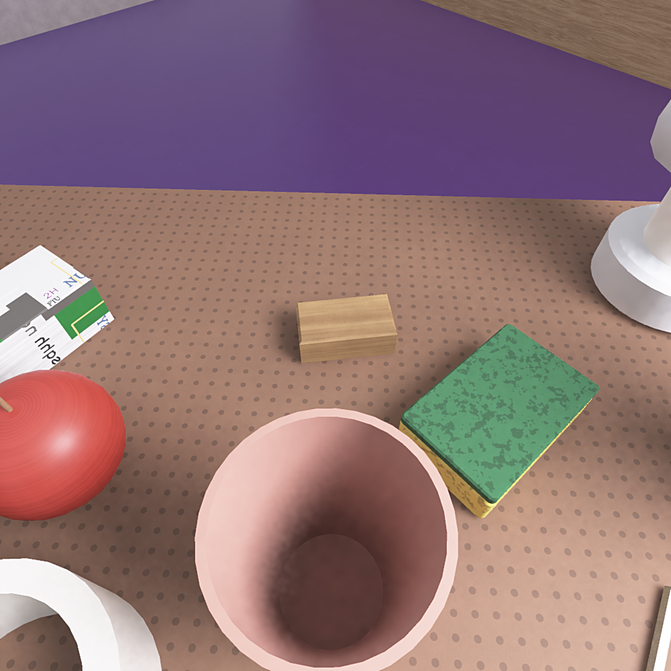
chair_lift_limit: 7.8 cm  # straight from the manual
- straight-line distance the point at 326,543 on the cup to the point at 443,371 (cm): 12
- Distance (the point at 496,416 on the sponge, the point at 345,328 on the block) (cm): 9
